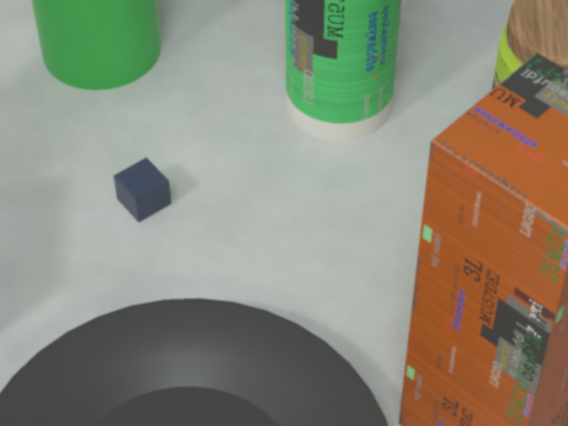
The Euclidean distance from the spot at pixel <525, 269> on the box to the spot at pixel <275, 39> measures 0.376 metres.
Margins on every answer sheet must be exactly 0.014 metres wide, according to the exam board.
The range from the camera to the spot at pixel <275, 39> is 0.849 metres.
